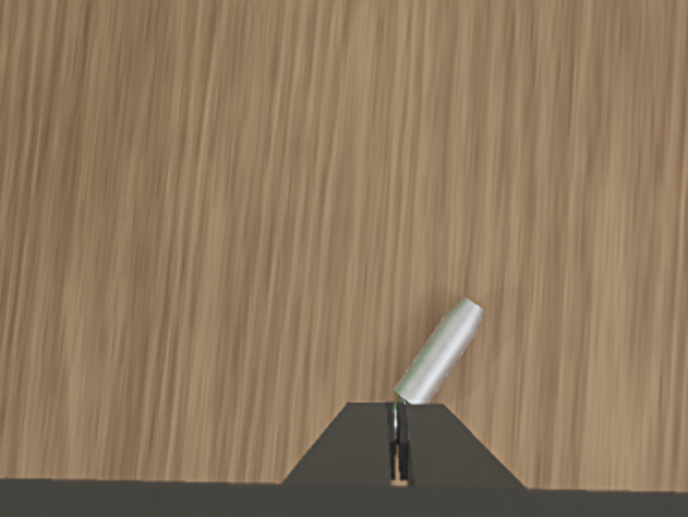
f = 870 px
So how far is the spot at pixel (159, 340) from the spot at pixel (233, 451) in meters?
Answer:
0.039 m
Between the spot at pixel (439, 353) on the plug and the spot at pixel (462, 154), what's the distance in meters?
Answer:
0.057 m
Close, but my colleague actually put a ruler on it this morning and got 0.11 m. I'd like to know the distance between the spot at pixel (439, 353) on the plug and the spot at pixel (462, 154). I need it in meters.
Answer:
0.11 m
